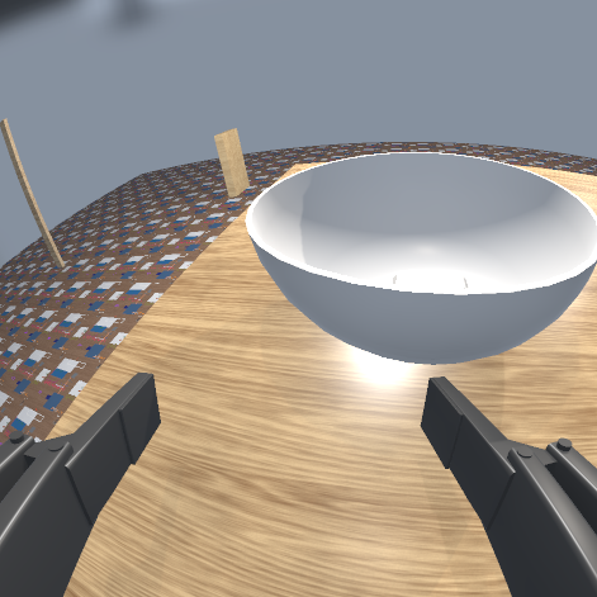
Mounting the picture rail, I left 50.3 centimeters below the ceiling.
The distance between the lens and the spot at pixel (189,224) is 259 centimeters.
